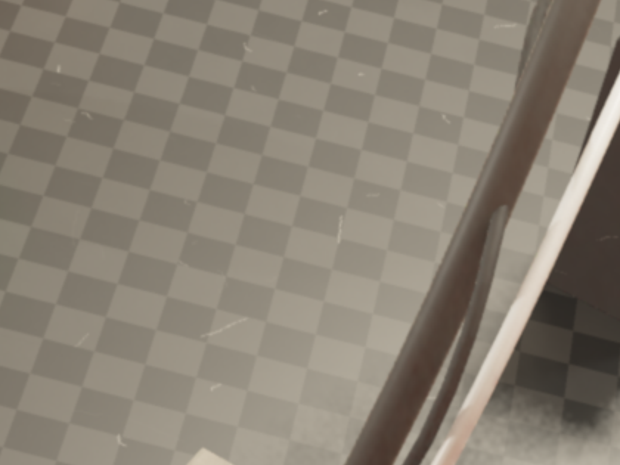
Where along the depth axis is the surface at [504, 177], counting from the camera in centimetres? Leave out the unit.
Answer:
72.3
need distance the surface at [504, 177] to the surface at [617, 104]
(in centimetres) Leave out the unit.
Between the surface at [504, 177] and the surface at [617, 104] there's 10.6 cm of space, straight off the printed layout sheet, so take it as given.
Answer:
10.6
